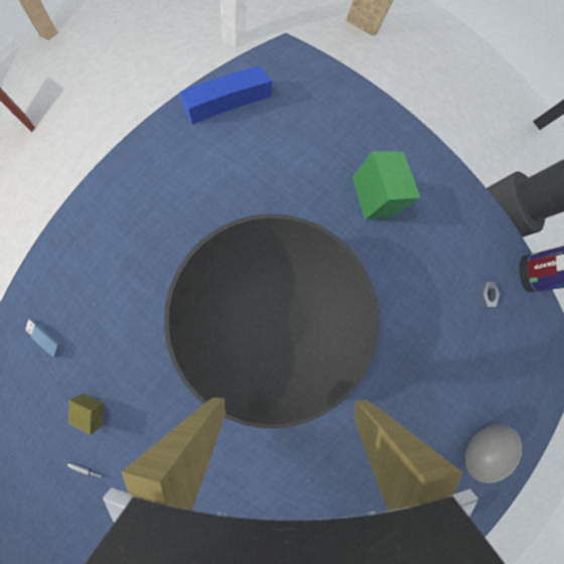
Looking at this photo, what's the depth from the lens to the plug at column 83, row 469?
6.3 inches
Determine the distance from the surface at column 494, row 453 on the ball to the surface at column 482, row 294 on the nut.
6.4 inches
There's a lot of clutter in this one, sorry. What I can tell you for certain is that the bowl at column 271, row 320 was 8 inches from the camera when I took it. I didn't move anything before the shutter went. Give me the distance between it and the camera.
8 inches
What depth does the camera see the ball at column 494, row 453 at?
6.5 inches
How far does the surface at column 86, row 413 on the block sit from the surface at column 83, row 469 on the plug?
3.2 inches
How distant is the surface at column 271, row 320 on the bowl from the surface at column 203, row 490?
6.6 inches
